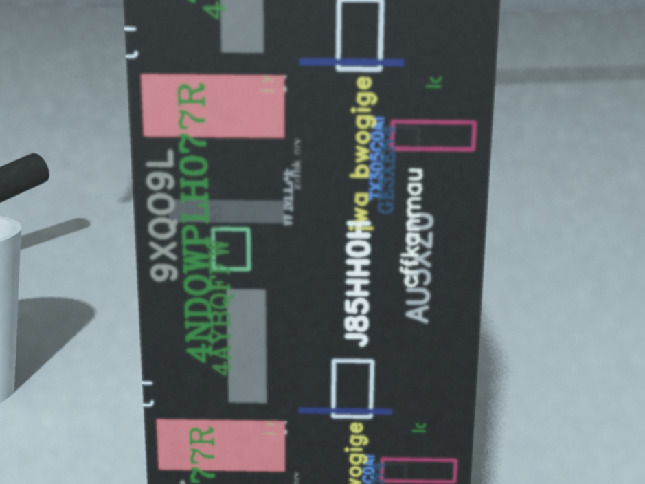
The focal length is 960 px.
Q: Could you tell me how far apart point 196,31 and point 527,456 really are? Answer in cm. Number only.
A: 31.8
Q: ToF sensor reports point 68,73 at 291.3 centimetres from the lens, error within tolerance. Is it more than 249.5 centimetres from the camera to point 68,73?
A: yes
